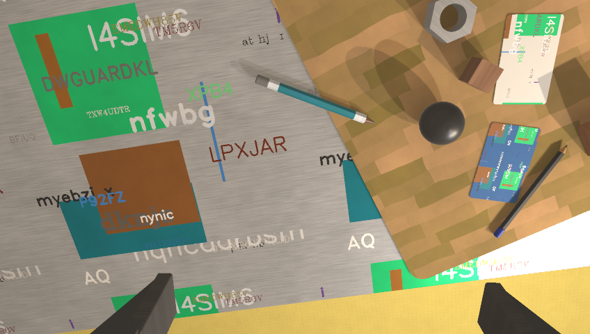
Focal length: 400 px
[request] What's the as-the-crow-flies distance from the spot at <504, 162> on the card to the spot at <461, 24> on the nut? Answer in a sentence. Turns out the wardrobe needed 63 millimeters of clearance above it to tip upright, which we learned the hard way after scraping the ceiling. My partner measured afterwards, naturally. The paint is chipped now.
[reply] From the spot at <504, 162> on the card to the spot at <461, 24> on the nut it is 157 millimeters.
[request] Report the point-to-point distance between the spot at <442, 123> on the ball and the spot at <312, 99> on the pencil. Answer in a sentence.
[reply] From the spot at <442, 123> on the ball to the spot at <312, 99> on the pencil it is 126 millimeters.
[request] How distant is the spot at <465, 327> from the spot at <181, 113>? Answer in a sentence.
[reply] Taking depth into account, the spot at <181, 113> and the spot at <465, 327> are 1584 millimeters apart.
